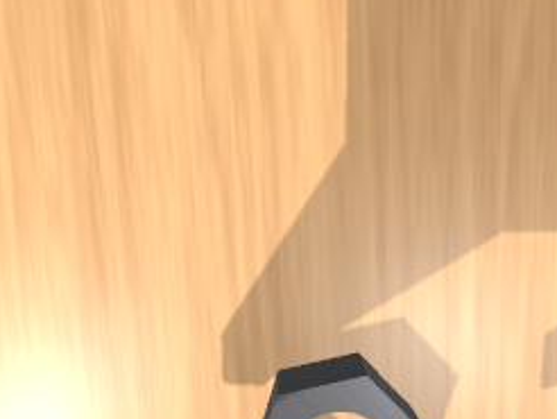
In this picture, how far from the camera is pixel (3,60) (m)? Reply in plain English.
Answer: About 0.138m.
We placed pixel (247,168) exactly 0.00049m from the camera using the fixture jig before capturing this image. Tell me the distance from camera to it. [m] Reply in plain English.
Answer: That 0.00049m doesn't fit this picture. I'd estimate 0.139m.
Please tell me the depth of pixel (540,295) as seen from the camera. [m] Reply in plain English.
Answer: Pixel (540,295) sits about 0.14m away.
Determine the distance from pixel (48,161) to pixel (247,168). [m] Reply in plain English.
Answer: Straight line: 0.043m.
